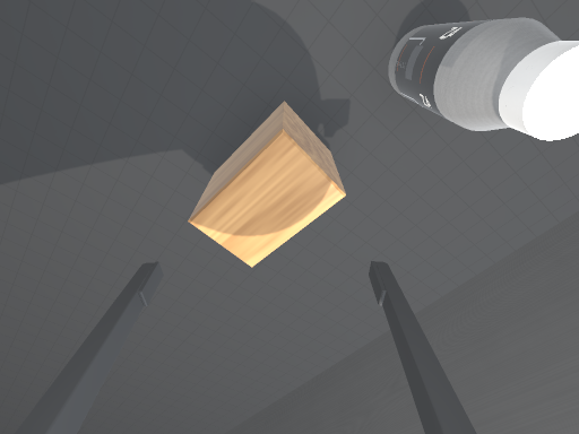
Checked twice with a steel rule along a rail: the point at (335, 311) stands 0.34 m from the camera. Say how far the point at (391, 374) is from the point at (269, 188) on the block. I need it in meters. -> I get 0.612 m.
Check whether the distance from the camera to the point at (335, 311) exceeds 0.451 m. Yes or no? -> No
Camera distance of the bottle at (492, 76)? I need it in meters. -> The depth is 0.107 m.
